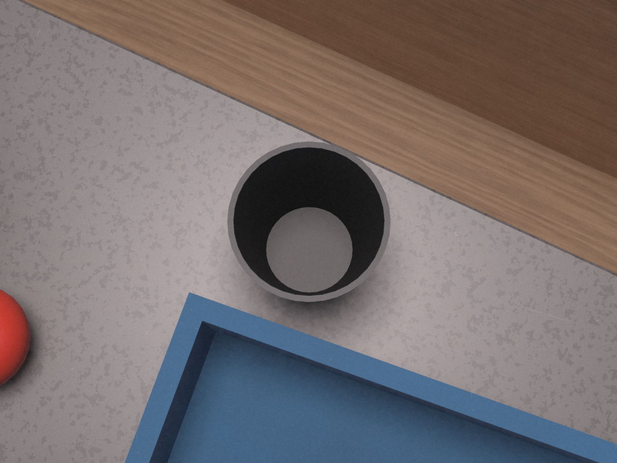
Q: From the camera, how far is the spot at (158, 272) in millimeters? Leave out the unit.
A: 574
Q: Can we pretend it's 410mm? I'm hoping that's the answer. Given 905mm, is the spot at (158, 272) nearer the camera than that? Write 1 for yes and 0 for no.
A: 1
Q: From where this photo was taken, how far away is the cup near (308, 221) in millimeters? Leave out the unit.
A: 575
